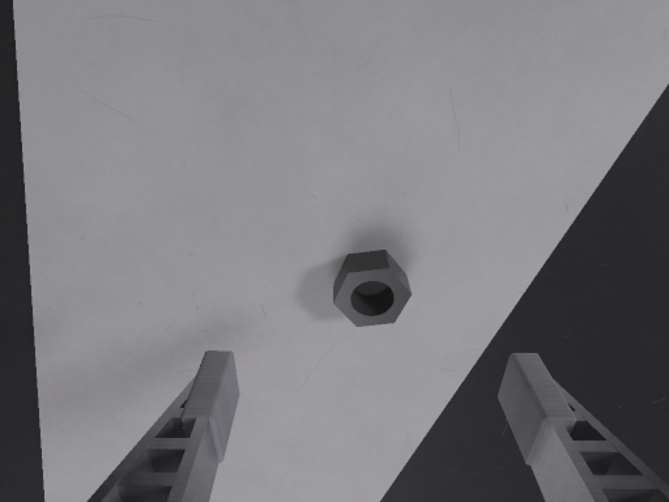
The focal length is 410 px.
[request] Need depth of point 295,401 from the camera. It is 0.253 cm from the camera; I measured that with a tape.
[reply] It looks closer to 0.253 m, so I'd double-check that 0.253 cm.
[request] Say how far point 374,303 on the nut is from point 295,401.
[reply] 0.094 m
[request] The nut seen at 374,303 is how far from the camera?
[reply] Maybe 0.204 m.
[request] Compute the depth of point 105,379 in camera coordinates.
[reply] 0.244 m from the camera.
